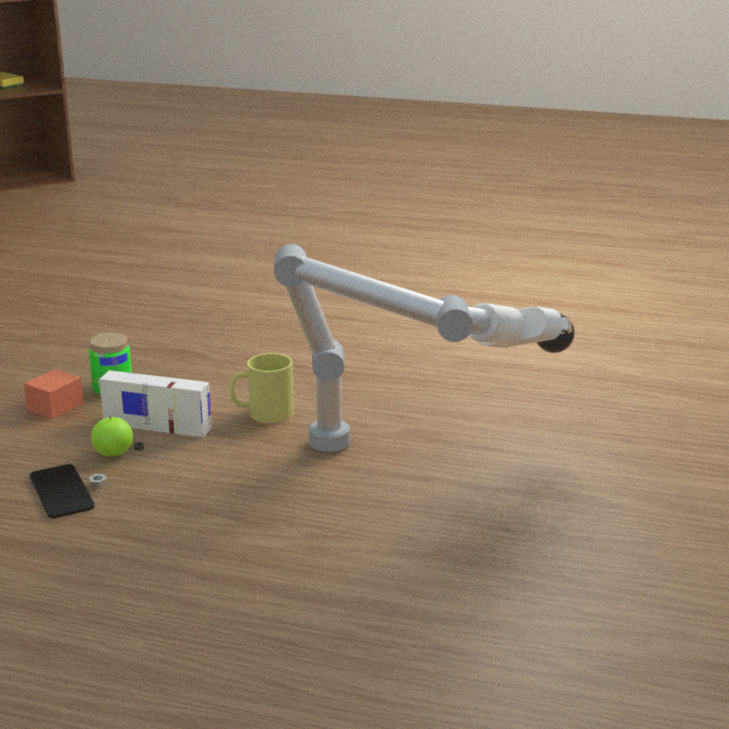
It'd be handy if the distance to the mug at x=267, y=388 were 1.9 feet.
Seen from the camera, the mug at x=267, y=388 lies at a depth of 7.3 feet.
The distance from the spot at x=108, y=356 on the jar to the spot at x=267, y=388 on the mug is 1.1 feet.
